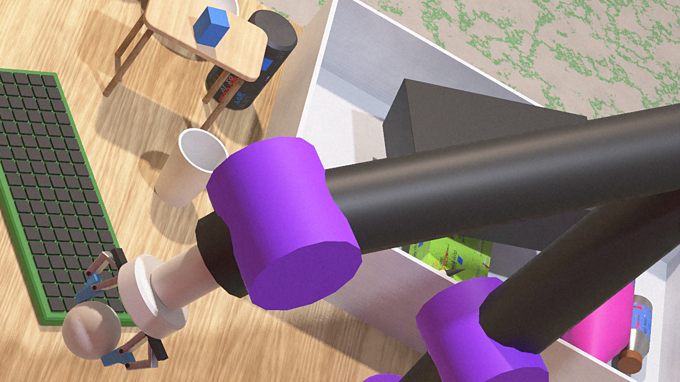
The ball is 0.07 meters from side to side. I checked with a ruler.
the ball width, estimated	0.07 meters
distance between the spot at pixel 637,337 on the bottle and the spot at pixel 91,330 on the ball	1.24 meters
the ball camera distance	2.83 meters
